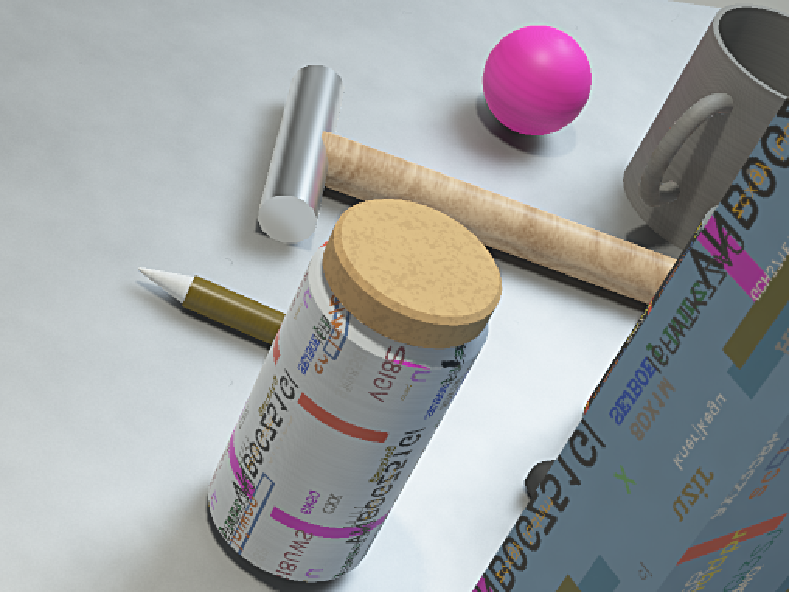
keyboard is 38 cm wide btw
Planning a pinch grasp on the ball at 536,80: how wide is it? 5.5 cm
